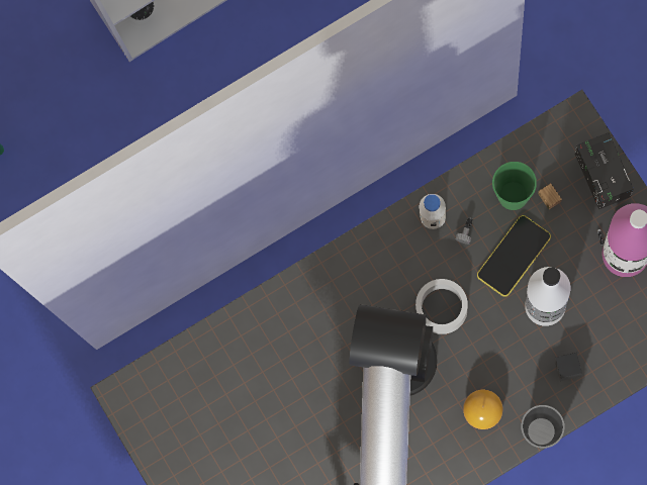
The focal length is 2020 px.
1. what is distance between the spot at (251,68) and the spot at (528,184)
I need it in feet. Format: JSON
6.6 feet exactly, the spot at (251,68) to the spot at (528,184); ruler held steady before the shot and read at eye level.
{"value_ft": 6.6}
